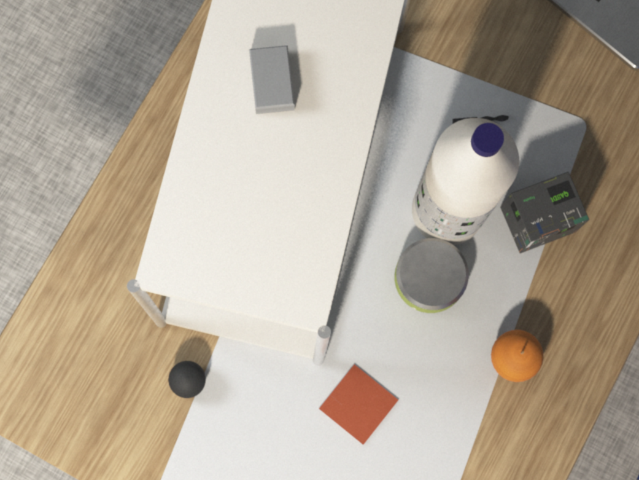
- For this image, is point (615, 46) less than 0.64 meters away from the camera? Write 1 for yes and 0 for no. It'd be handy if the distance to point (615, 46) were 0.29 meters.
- 0
